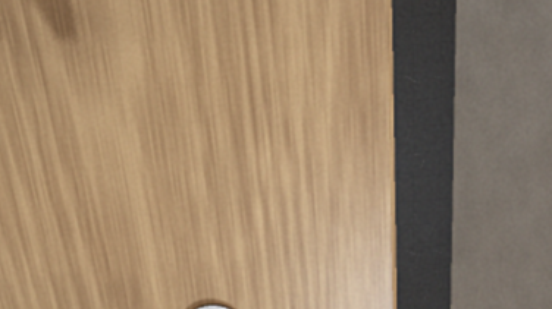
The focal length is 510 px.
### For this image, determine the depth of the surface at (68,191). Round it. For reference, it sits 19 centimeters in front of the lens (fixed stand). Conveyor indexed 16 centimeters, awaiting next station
The camera is 19 centimeters from the surface at (68,191).

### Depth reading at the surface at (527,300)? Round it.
It's 74 centimeters away.

